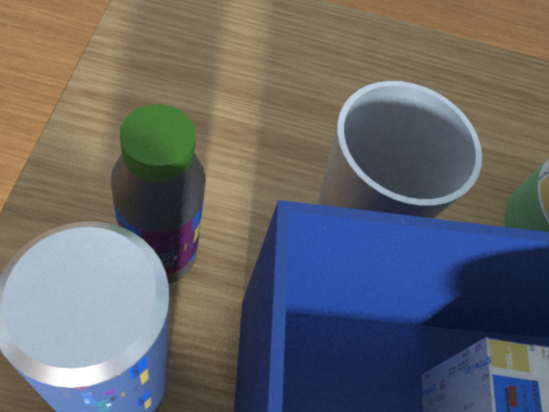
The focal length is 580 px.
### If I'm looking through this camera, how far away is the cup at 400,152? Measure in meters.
0.319

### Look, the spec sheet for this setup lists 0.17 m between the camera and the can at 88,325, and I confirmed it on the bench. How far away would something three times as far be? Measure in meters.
0.51

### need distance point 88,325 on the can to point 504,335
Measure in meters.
0.247

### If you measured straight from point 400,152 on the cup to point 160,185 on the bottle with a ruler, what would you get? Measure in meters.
0.141

